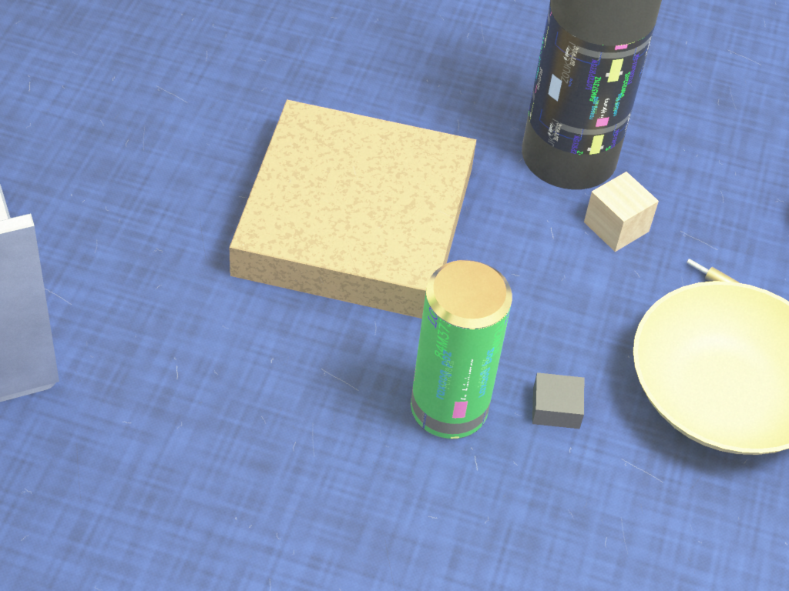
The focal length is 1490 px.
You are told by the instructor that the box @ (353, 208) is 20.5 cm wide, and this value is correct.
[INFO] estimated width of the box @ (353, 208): 20.5 cm.
